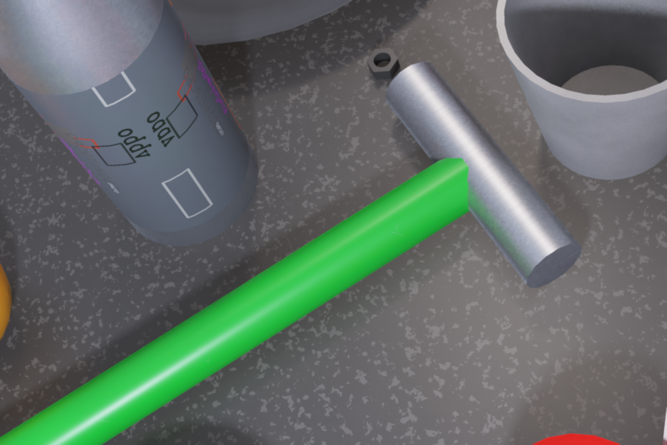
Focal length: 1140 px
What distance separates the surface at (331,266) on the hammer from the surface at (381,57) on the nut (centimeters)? 11.8 centimeters
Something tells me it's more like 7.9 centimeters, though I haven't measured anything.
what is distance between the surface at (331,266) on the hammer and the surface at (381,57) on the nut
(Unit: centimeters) 11.8 centimeters
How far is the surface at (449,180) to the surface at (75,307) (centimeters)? 17.8 centimeters
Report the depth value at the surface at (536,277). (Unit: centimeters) 45.8 centimeters
